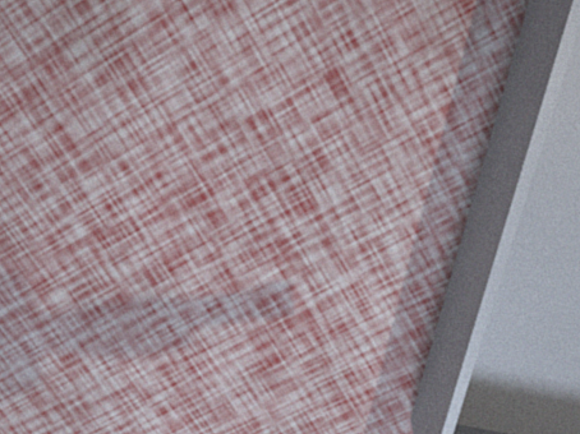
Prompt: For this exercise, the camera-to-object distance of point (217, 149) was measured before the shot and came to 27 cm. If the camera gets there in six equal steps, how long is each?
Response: 4.5 cm

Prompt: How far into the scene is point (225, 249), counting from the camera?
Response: 28.3 cm

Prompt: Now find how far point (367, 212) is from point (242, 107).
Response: 6.6 cm

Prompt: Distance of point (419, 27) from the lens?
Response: 25.1 cm

